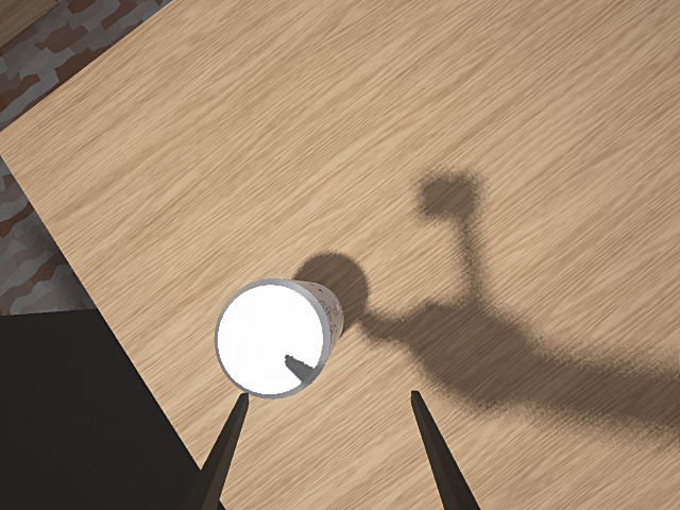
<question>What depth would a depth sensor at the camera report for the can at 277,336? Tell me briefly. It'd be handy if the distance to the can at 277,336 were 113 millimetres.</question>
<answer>Looks like 179 millimetres.</answer>
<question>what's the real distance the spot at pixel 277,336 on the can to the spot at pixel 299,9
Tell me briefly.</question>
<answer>Roughly 330 millimetres in a straight line.</answer>
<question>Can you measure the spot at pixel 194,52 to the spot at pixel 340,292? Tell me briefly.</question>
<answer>Just about 285 millimetres.</answer>
